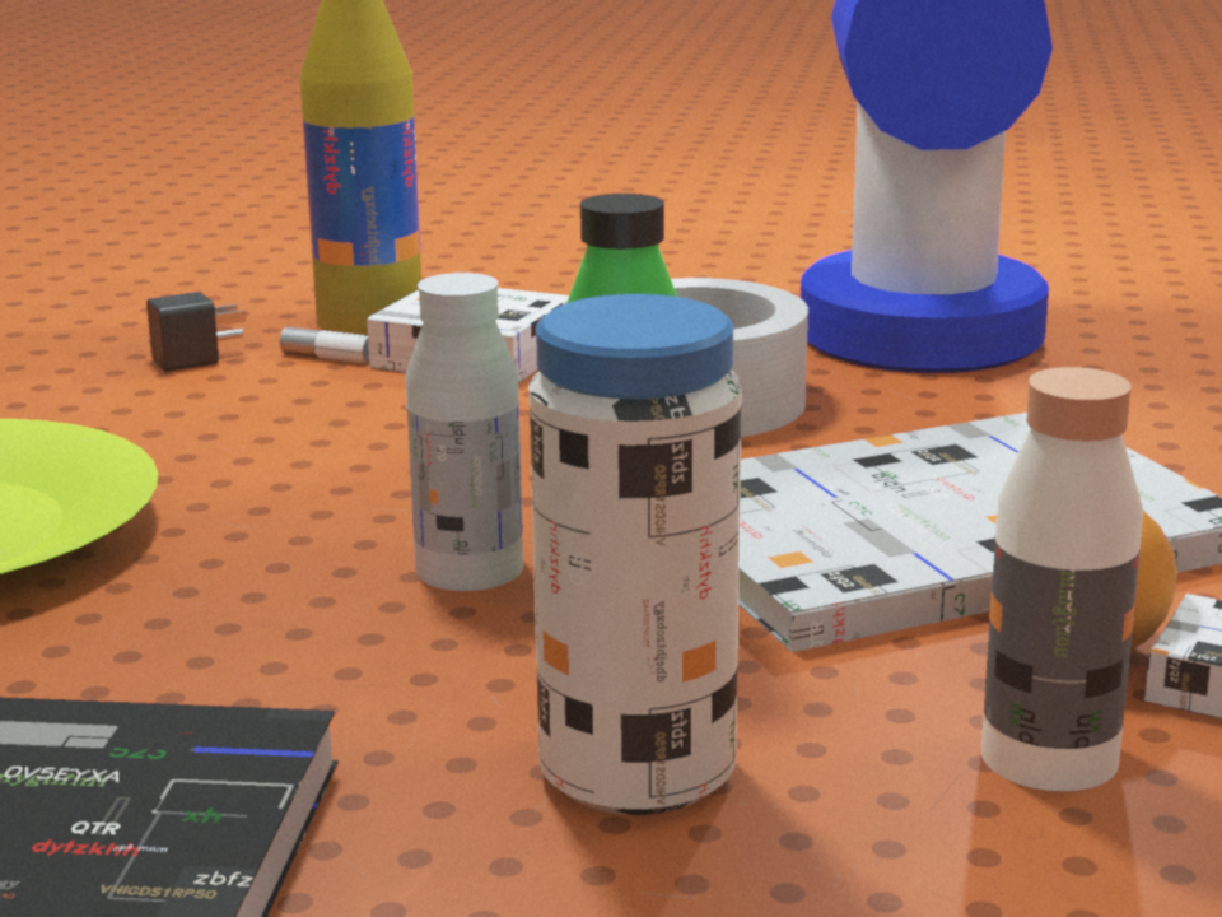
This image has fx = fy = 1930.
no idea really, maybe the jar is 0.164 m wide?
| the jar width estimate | 0.061 m. |
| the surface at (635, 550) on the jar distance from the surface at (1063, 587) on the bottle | 0.132 m. |
